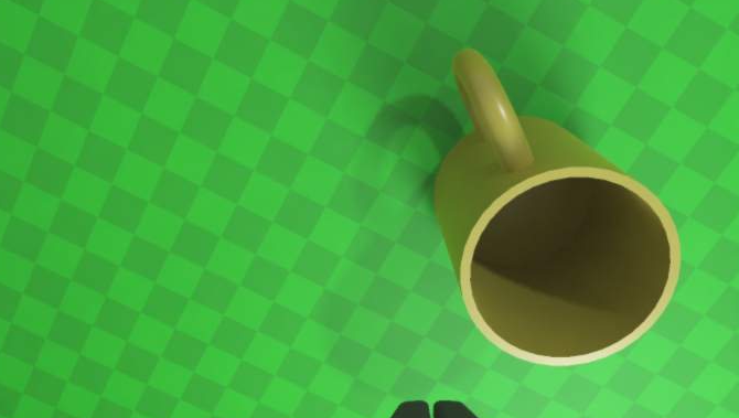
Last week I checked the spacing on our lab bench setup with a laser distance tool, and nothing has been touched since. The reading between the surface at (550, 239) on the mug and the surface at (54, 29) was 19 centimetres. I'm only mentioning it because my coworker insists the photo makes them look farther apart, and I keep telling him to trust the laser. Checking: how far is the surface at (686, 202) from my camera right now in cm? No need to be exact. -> 25 centimetres
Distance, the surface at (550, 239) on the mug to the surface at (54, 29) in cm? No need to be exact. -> 19 centimetres
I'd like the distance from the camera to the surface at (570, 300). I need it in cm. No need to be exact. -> 22 centimetres
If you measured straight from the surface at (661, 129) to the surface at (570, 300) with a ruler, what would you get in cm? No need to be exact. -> 7 centimetres
